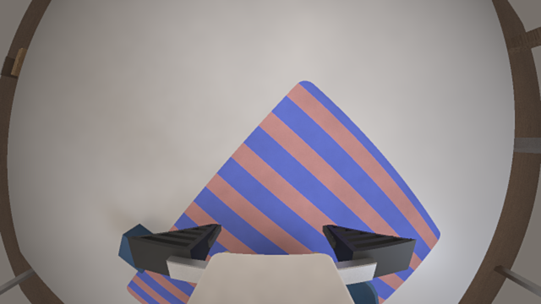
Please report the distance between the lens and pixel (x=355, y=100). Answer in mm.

170 millimetres

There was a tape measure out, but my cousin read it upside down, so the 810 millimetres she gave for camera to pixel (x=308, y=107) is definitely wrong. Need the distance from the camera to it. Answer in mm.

169 millimetres

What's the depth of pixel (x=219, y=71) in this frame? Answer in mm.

166 millimetres

